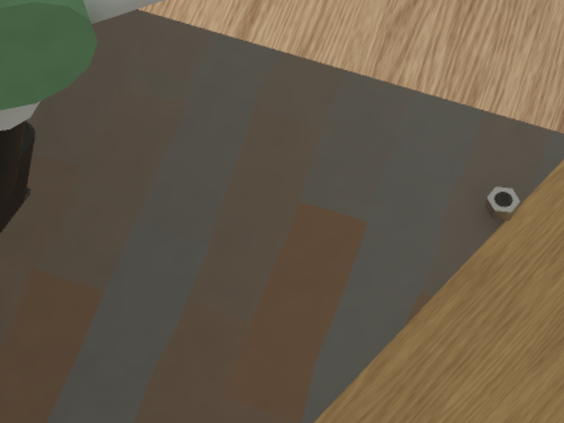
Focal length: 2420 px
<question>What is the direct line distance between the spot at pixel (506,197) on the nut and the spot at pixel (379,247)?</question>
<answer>Somewhere around 0.09 m.</answer>
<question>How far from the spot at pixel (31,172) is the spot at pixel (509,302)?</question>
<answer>It comes to 0.32 m.</answer>
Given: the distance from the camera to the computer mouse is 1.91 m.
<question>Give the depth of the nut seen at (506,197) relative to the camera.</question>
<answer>1.6 m, roughly.</answer>
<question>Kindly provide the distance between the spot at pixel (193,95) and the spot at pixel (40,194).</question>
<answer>0.13 m or so.</answer>
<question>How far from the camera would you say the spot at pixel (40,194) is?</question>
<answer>Close to 1.58 m.</answer>
